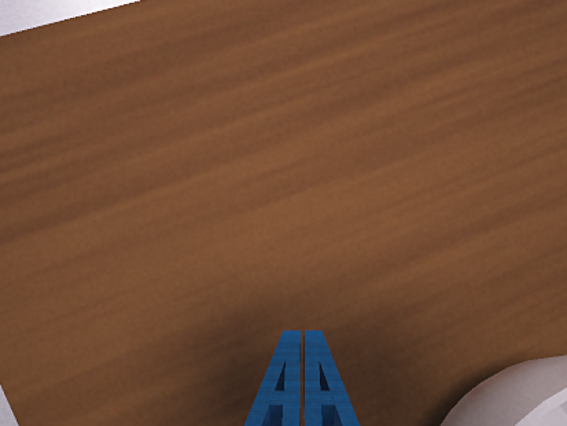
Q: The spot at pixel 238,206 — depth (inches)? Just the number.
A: 4.9
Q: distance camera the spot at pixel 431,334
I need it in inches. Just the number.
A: 5.5
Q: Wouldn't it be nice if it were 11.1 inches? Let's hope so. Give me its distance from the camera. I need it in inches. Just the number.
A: 5.5
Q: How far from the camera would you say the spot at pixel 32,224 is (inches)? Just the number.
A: 4.6
